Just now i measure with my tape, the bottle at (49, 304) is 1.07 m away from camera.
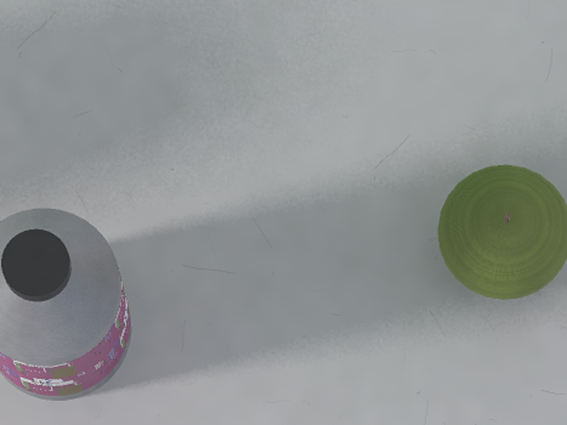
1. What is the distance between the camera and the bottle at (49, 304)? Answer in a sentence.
The answer is 1.07 m.
